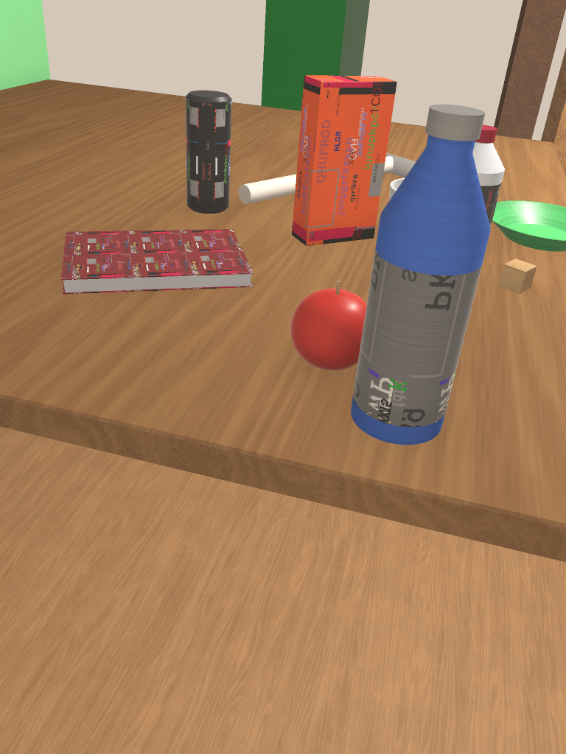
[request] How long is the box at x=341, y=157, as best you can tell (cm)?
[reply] 17.3
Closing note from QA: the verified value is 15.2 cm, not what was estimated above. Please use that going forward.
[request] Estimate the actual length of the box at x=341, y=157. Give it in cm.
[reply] 15.2
